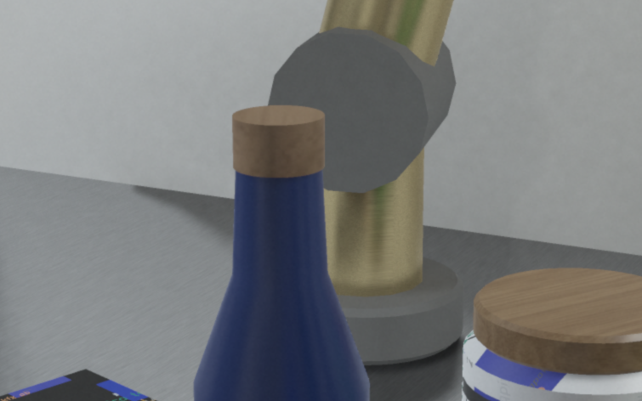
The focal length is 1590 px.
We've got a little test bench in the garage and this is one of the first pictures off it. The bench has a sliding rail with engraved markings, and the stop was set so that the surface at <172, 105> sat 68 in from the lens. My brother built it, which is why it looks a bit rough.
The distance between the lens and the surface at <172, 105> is 68 in.
